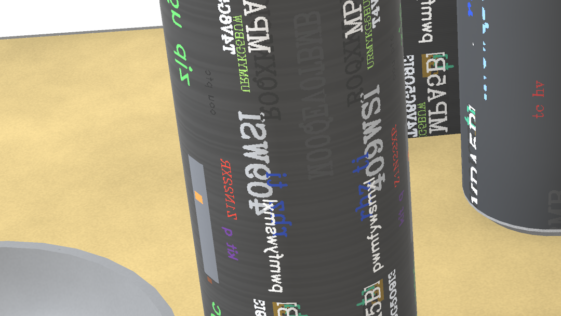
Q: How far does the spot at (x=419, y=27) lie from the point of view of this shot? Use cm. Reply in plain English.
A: Approximately 47.1 centimeters.
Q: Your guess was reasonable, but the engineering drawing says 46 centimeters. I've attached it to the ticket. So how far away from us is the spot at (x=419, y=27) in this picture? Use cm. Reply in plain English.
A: That's 46 centimeters.
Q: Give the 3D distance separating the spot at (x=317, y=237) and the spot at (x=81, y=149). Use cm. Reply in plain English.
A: It comes to 18.6 centimeters.
